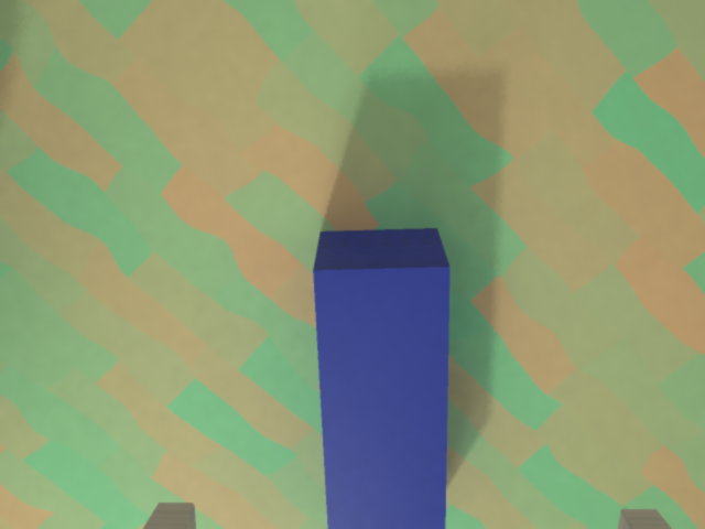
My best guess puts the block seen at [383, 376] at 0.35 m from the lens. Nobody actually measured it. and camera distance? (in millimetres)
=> I'd say 205 millimetres.
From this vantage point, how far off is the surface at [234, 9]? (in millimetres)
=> Roughly 203 millimetres from the viewpoint.
